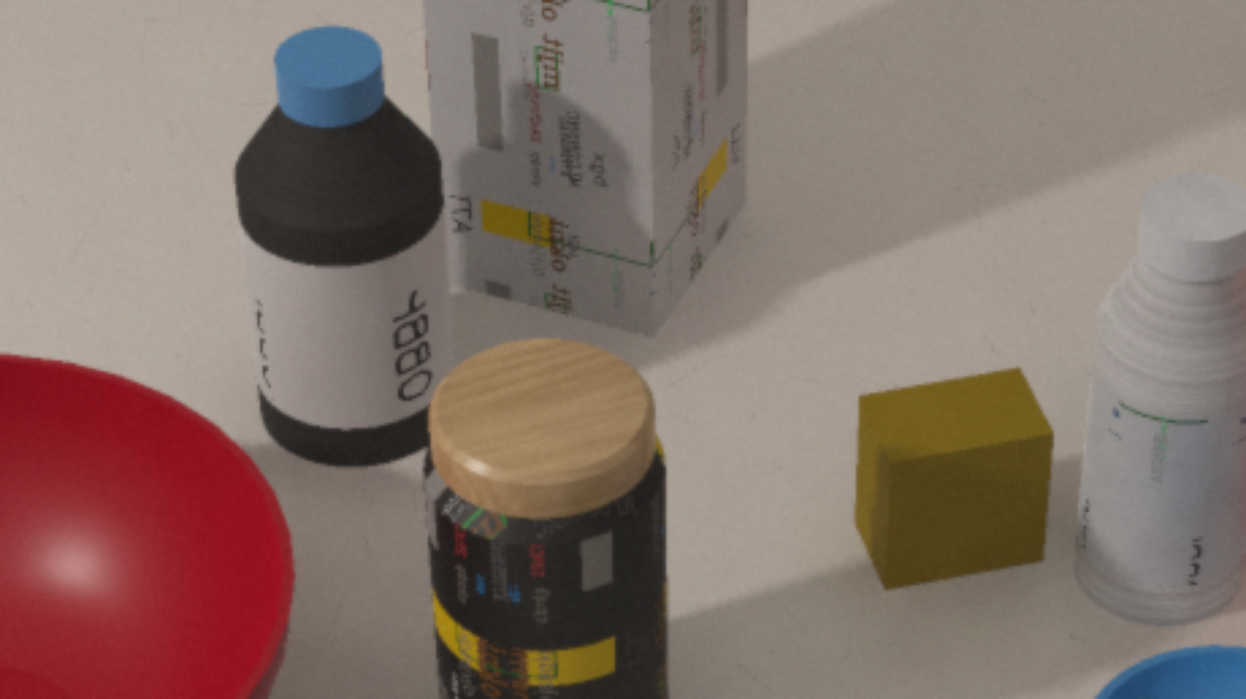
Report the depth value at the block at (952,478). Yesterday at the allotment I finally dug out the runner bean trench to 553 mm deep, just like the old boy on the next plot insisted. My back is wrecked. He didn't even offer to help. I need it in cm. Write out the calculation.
Physical size ~ 5.5 cm
Endpoints: (857, 495), (1049, 461)
Size in pixels = sqrt((1049 - 857)**2 + (495 - 461)**2) = 195 px
Focal length ~ 3730 px
Distance from the camera = focal length * physical size / size in pixels = 3730 * 5.5 / 195 = 105.2 cm
